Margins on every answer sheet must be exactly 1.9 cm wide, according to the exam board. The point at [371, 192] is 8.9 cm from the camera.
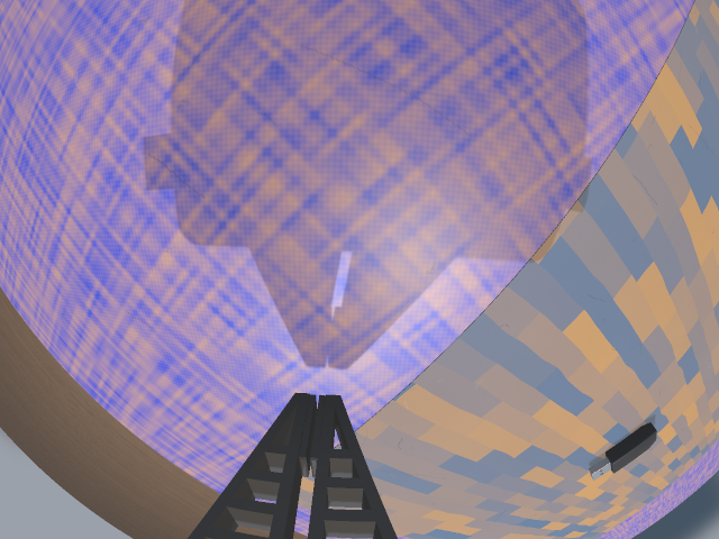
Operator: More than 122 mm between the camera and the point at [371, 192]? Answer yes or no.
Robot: No.
